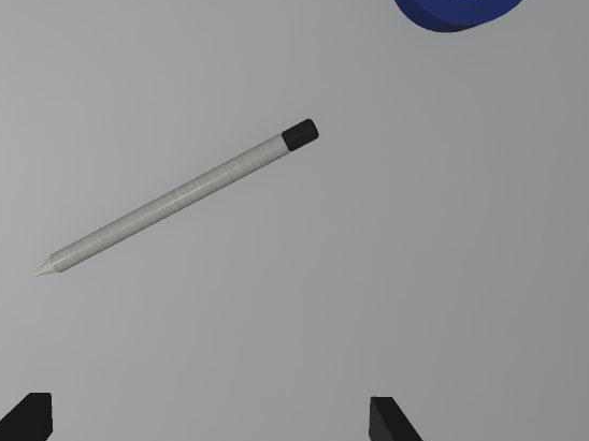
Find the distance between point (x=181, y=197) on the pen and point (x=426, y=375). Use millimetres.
139 mm
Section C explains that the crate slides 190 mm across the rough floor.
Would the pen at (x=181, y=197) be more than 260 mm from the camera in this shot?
Nope
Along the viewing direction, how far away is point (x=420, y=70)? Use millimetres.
211 mm
